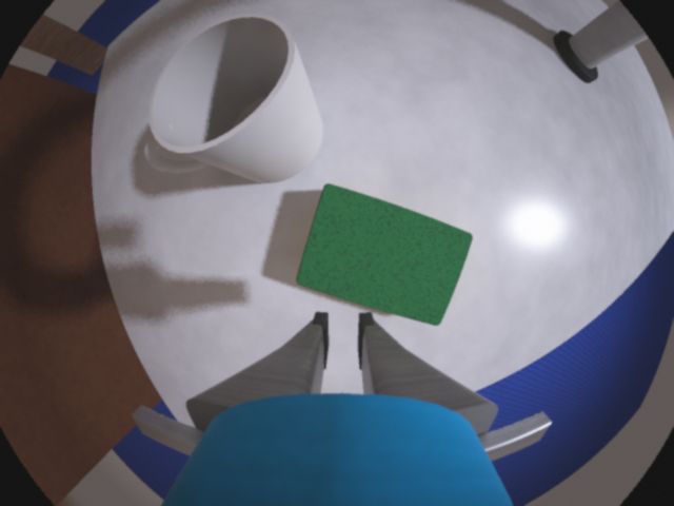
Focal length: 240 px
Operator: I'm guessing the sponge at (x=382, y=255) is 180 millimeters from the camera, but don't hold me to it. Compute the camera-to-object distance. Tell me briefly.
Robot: 159 millimeters from the camera.
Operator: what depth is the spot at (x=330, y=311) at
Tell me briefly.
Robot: About 200 millimeters.
